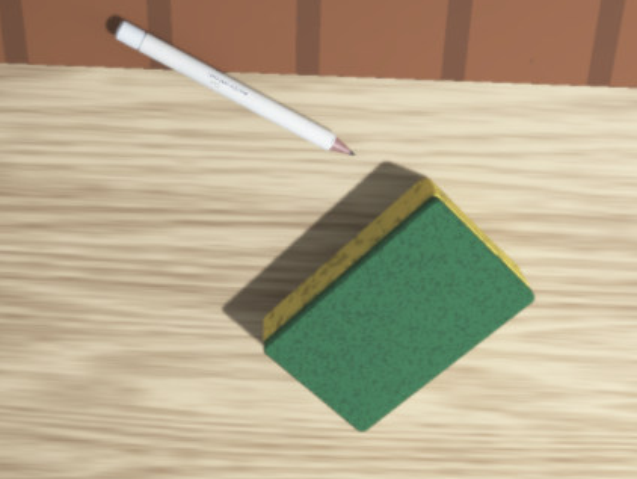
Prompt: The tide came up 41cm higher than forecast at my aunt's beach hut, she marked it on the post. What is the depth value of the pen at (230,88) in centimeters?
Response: ~30.8cm

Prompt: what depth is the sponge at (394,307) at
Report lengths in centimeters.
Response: ~32.9cm

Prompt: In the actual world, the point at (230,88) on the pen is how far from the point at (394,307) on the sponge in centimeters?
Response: ~10.3cm

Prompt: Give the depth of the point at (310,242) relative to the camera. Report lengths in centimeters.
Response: ~34.4cm

